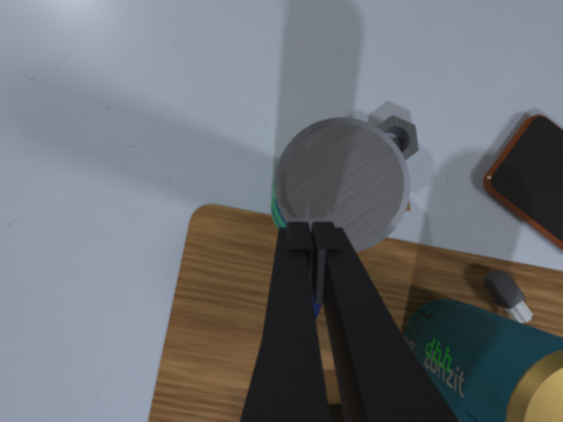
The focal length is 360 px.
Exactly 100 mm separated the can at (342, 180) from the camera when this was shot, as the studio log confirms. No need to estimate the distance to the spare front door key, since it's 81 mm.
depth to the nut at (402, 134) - 197 mm
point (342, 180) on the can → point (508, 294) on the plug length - 148 mm
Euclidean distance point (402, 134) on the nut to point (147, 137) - 142 mm
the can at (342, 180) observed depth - 100 mm
